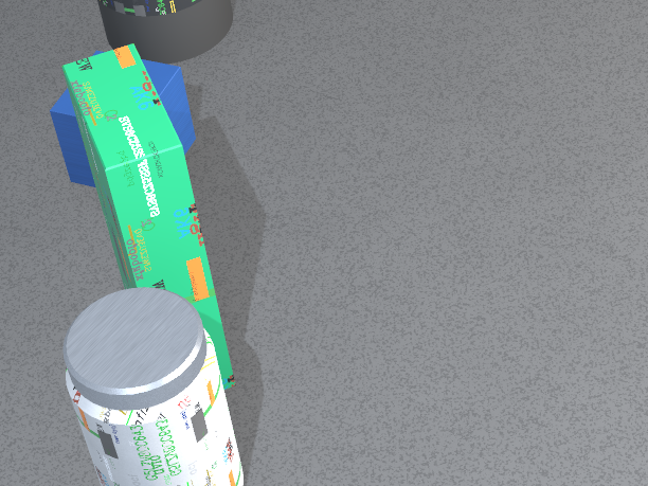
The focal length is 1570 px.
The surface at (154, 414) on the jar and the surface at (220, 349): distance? Estimated: 122 millimetres.
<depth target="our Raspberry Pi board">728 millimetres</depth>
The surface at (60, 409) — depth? Roughly 843 millimetres.
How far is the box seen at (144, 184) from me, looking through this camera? It's roughly 725 millimetres from the lens.
